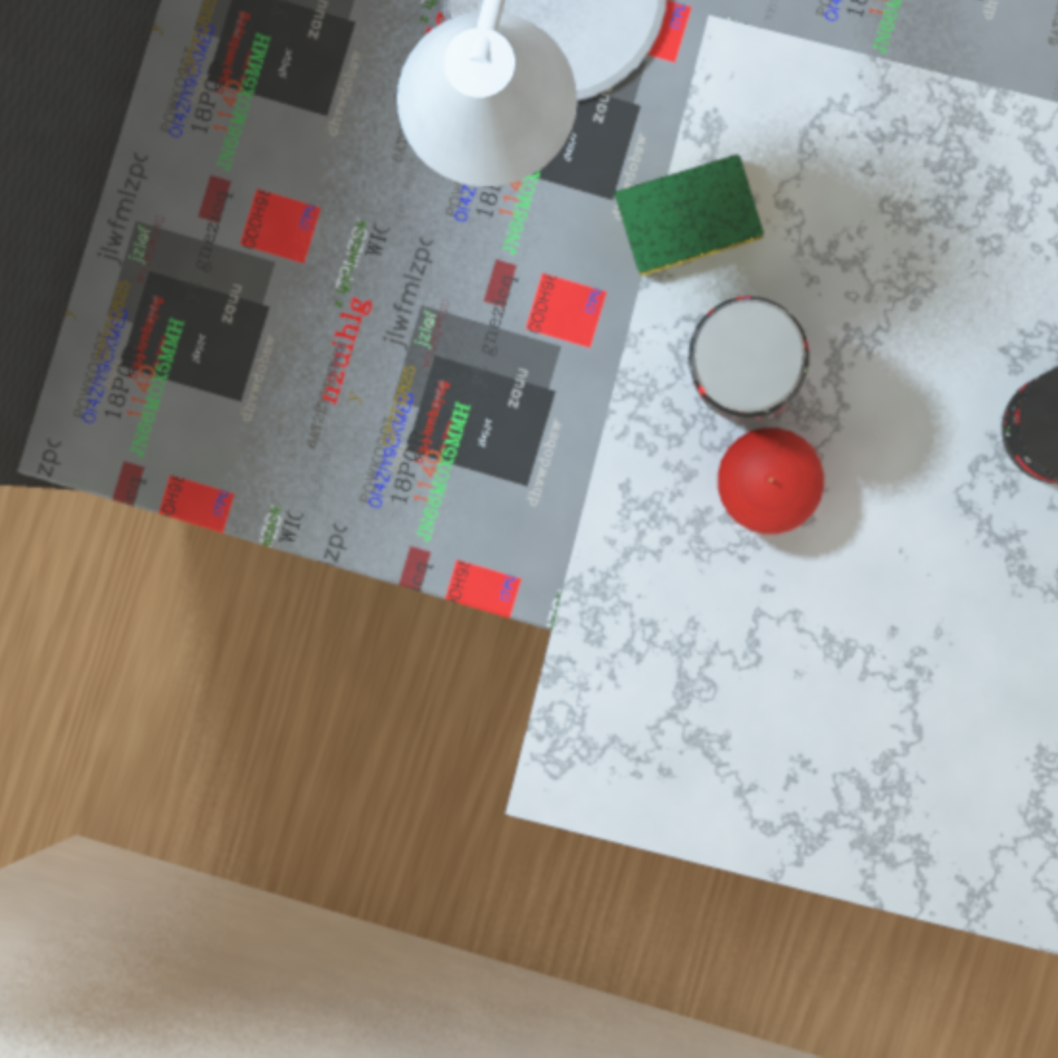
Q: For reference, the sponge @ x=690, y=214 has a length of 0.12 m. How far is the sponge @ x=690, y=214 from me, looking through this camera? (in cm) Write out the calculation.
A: Actual span ≈ 12.0 cm (from the question)
Endpoints: (626, 234), (751, 195)
Apparent span = √((751 - 626)² + (234 - 195)²) = 131 px
Focal length ≈ 3540 px
Distance = focal length × actual span / apparent span = 3540 × 12.0 / 131 = 324.3 cm
